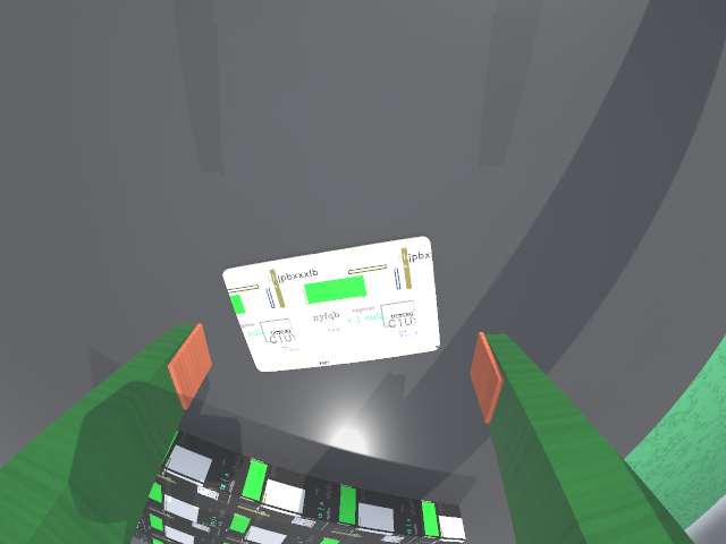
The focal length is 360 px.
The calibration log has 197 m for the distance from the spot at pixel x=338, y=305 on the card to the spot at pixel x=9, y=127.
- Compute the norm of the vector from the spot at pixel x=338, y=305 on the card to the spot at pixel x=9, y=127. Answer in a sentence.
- Roughly 197 mm. The 197 m figure must have the wrong number or unit.
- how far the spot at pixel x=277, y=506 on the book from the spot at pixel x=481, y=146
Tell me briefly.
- About 206 mm, straight-line.
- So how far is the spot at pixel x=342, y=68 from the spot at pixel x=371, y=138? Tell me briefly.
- It comes to 28 mm.
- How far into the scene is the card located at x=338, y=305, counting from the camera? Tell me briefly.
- Estimated at 150 mm.
